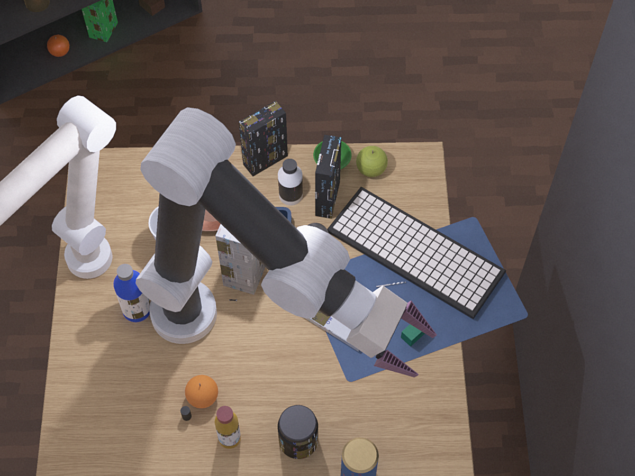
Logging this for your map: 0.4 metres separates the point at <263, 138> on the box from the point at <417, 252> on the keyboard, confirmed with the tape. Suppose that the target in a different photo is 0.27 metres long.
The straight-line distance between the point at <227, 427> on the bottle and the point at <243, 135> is 0.6 metres.
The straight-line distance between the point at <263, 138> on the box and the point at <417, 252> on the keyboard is 0.4 metres.
